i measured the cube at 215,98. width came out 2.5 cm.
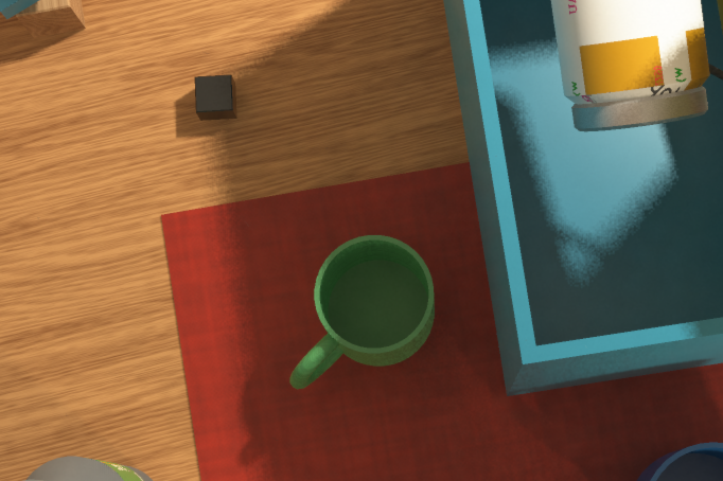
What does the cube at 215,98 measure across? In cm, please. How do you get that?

Actual size = 2.5 cm, as given
Answer: 2.5 cm
